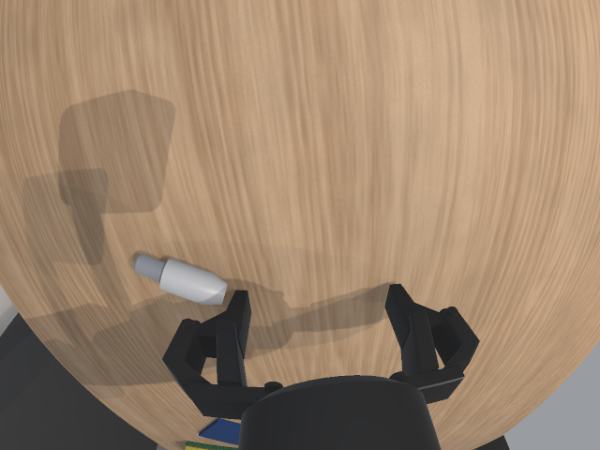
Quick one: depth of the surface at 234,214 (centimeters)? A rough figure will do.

The range from the camera to the surface at 234,214 is 10 centimetres.

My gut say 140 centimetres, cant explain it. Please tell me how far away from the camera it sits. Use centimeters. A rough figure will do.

The depth of the surface at 234,214 is 10 centimetres.

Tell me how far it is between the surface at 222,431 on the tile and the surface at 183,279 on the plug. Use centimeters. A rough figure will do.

A straight line from the surface at 222,431 on the tile to the surface at 183,279 on the plug would be 21 centimetres long.

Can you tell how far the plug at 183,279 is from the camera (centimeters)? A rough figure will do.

The plug at 183,279 sits 10 centimetres from the camera.

